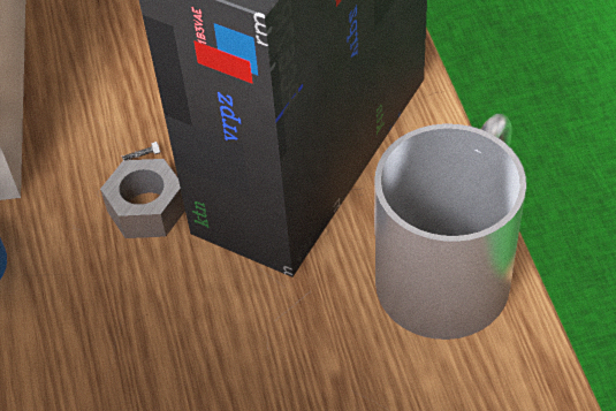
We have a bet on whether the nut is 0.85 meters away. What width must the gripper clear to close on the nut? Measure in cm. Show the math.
Distance from the camera ≈ 64.1 cm
Edge pixels: (104, 200), (181, 196)
Apparent span = sqrt((181 - 104)^2 + (200 - 196)^2) = 77 px
Focal length ≈ 1190 px
True span = distance from the camera * apparent span / focal length = 64.1 * 77 / 1190 = 4.1 cm
